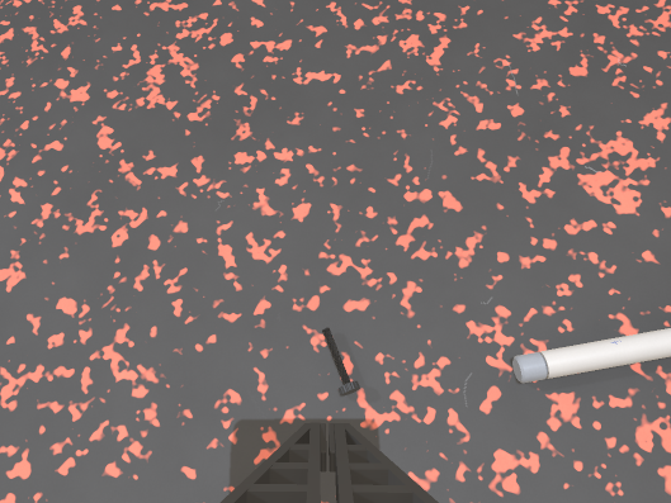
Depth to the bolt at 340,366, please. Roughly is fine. 26 cm
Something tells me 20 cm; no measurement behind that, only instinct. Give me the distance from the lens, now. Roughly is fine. 26 cm
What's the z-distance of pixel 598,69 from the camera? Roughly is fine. 33 cm
